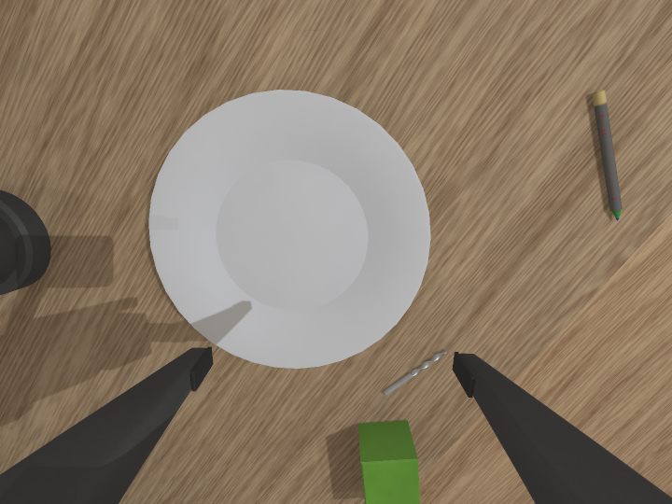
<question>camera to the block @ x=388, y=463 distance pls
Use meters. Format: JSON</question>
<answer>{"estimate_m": 0.268}</answer>
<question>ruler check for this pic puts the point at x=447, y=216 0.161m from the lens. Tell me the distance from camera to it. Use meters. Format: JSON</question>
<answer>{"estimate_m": 0.161}</answer>
